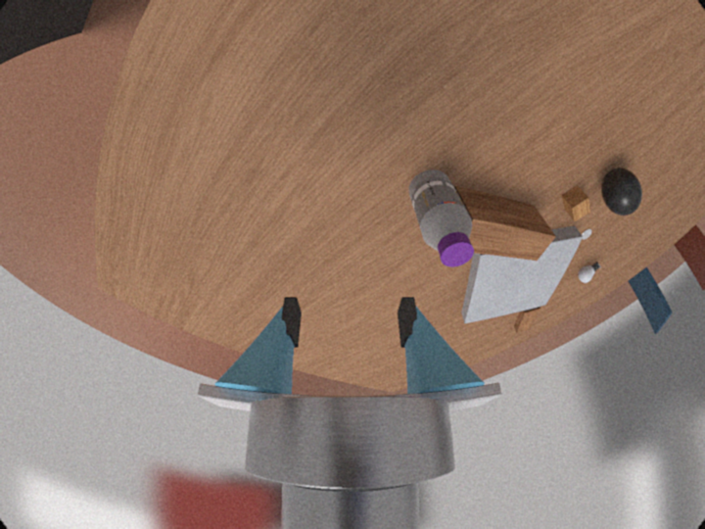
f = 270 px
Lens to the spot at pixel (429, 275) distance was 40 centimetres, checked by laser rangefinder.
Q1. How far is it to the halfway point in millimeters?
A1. 200 millimeters.

